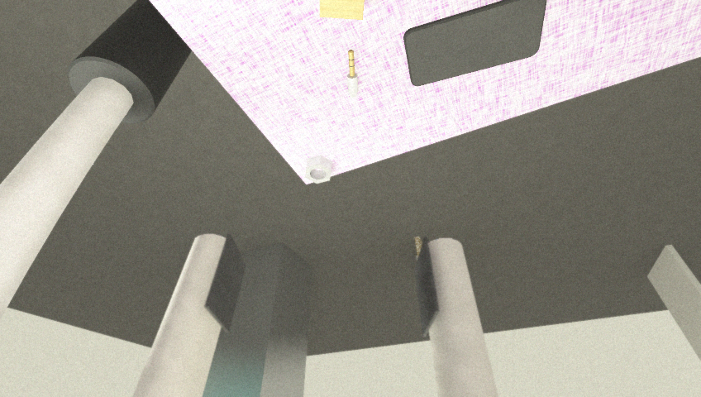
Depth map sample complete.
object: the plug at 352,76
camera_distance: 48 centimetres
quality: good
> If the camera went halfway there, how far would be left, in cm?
24 centimetres.
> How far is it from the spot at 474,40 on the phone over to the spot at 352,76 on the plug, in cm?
17.4 centimetres.
